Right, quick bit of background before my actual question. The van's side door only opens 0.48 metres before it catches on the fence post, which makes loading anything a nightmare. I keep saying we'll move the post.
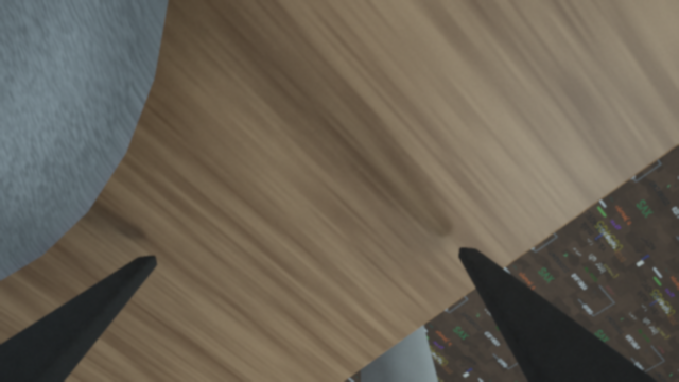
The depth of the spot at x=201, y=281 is 0.13 metres.
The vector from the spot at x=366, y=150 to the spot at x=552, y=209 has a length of 0.06 metres.
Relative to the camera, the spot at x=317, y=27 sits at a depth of 0.1 metres.
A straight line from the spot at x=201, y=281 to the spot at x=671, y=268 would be 1.47 metres long.
